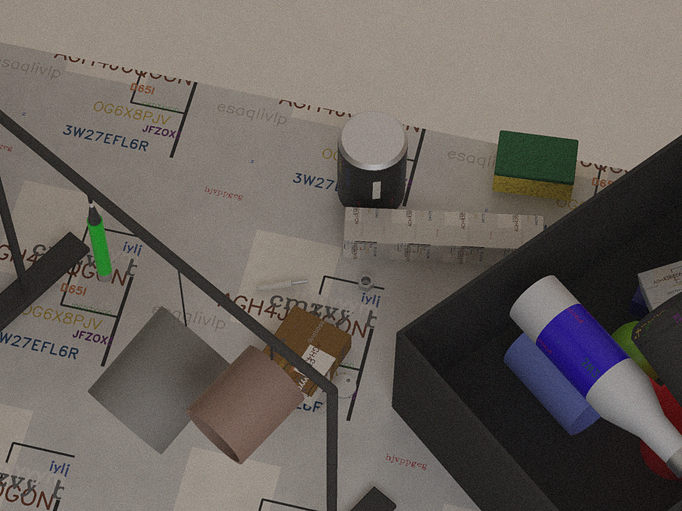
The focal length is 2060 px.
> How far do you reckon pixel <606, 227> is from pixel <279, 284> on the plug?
0.35 m
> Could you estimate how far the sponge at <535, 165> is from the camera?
2.22 m
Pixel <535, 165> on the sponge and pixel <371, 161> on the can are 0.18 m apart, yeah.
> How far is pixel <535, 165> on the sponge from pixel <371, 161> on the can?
0.18 m
